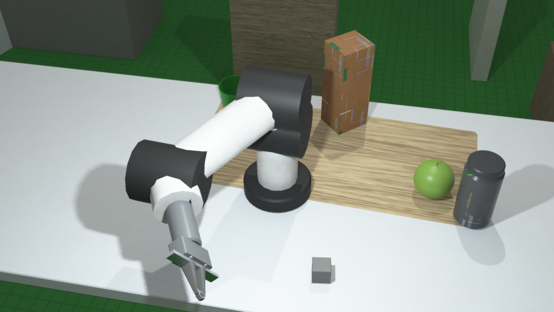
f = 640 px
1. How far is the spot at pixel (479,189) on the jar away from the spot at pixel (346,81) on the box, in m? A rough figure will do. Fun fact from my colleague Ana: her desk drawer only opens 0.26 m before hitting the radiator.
0.36 m
